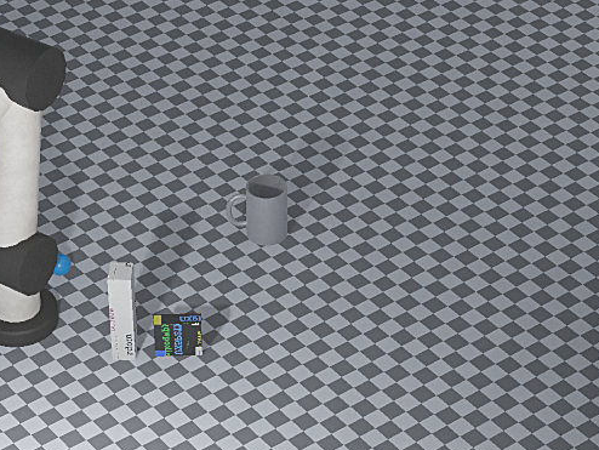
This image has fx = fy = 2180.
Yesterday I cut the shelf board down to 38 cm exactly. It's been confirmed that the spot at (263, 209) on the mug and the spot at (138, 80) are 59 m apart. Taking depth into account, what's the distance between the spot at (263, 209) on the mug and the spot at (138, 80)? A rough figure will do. It looks closer to 59 cm, so I'd double-check that 59 m.
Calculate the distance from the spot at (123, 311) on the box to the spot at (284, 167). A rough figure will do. Approx. 62 cm.
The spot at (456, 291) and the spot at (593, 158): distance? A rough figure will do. Approx. 49 cm.
